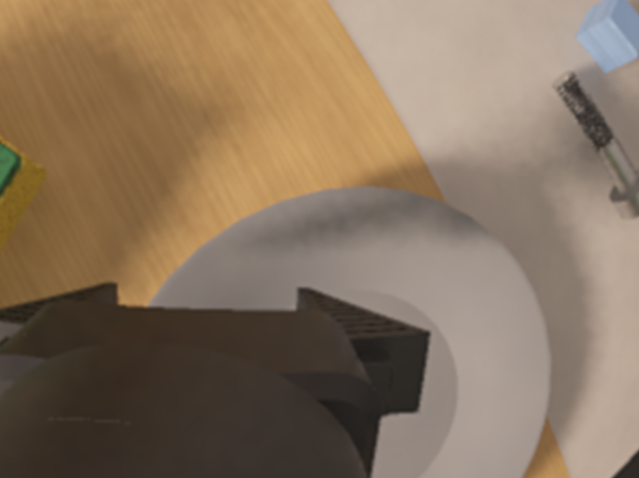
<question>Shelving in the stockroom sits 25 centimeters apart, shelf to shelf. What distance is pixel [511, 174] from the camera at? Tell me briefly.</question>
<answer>Looks like 24.2 centimeters.</answer>
